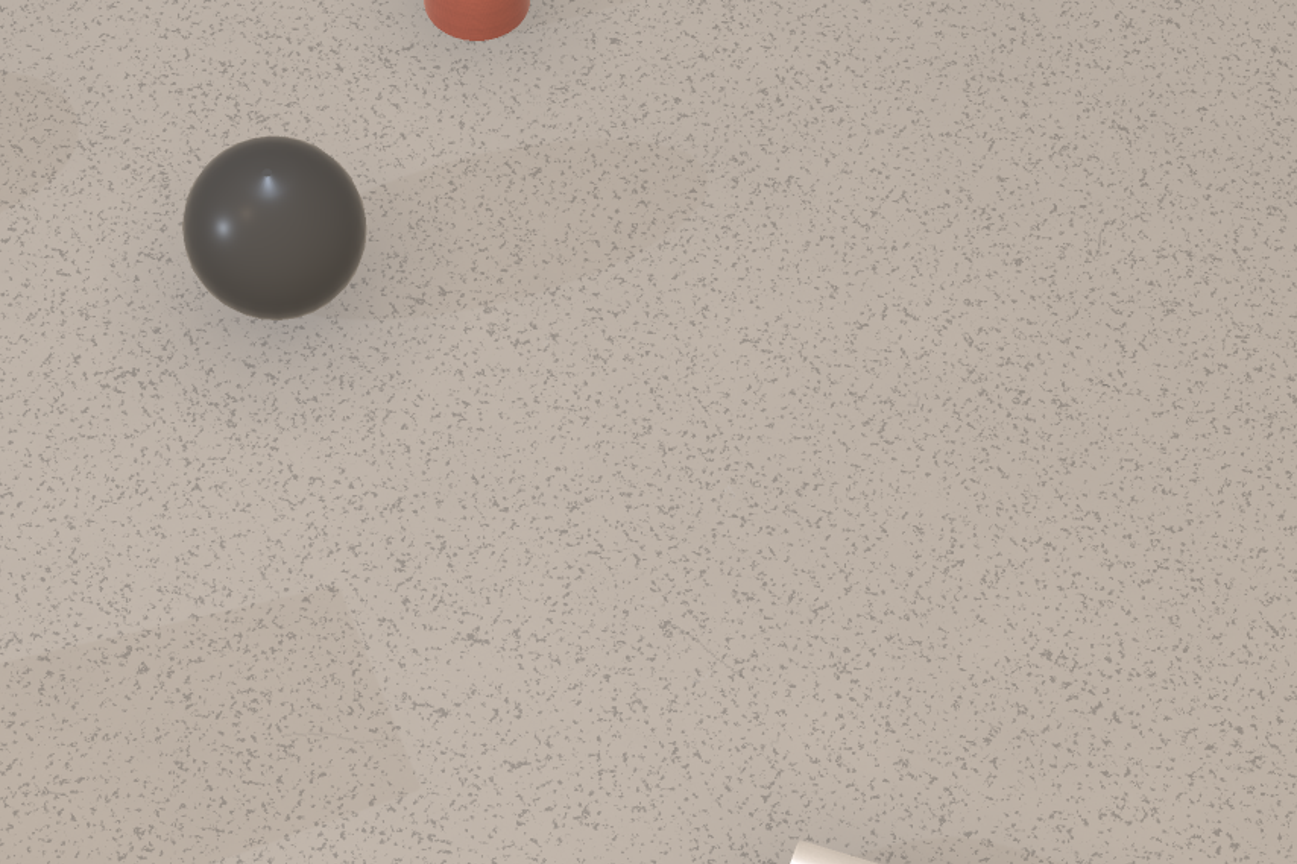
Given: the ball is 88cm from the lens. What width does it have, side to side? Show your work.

Distance from the camera ≈ 88.0 cm (your figure)
Edge pixels: (184, 241), (363, 215)
Apparent span = √((363 - 184)² + (241 - 215)²) = 181 px
Focal length ≈ 2950 px
Real span = distance from the camera × apparent span / focal length = 88.0 × 181 / 2950 = 5.4 cm
